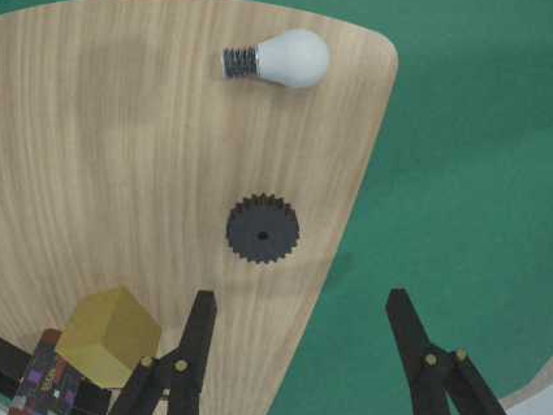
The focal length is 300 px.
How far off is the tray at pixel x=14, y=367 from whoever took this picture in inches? 8
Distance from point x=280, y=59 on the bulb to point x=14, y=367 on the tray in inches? 15
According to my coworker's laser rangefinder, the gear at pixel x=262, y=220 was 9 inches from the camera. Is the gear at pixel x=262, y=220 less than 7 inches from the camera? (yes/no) No
